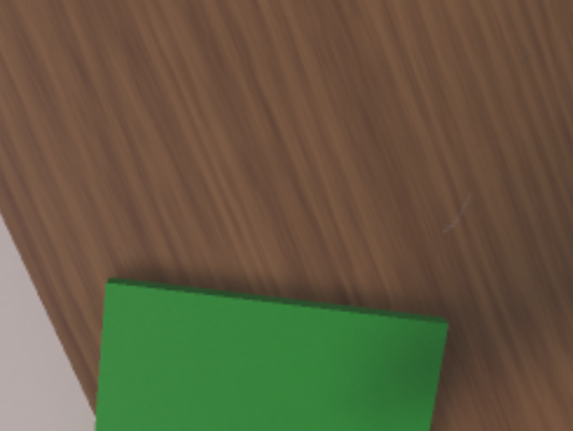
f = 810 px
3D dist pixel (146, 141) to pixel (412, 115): 5.7 centimetres.
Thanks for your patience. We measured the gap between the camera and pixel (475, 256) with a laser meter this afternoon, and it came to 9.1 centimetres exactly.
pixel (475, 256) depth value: 9.1 centimetres.
